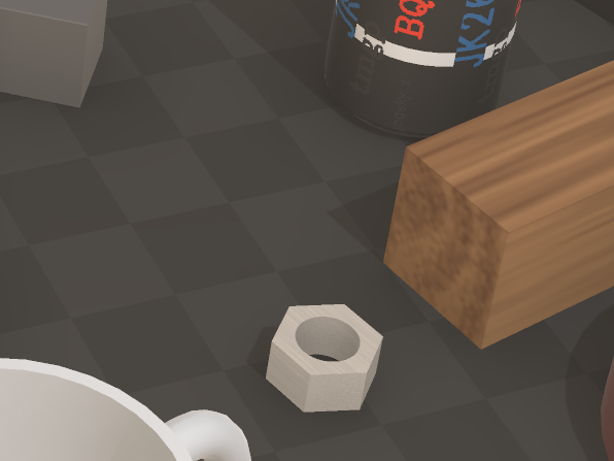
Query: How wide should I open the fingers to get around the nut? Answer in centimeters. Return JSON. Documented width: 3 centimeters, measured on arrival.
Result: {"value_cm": 3}
